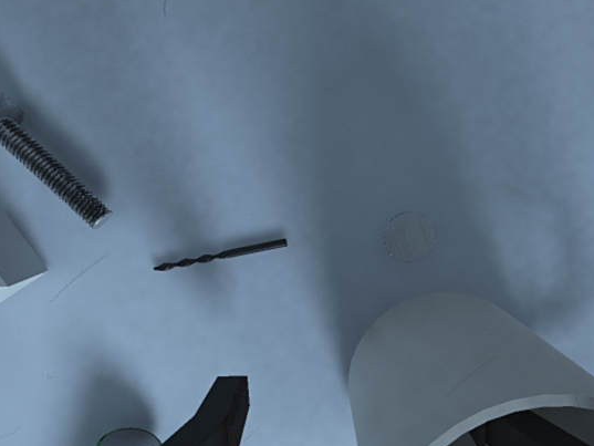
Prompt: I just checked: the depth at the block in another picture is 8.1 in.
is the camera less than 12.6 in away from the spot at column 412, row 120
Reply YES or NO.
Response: YES

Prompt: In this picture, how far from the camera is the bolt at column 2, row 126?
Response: about 6.6 in

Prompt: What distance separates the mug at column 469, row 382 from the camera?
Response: about 4.4 in

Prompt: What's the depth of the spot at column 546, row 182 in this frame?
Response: about 7 in

